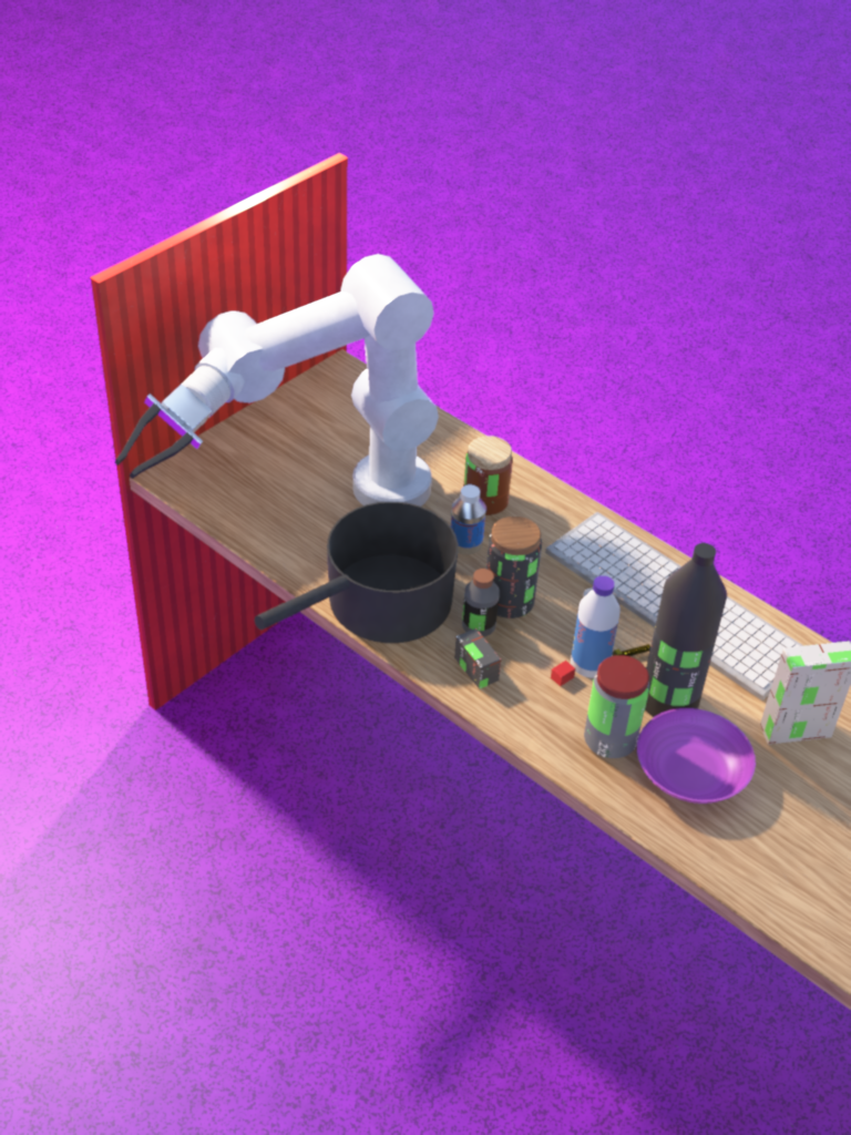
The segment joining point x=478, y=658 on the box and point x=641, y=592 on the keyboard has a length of 0.32 m.
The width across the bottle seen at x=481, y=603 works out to 0.05 m.
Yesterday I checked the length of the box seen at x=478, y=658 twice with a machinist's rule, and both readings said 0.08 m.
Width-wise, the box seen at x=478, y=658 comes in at 0.05 m.
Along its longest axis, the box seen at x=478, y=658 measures 0.08 m.
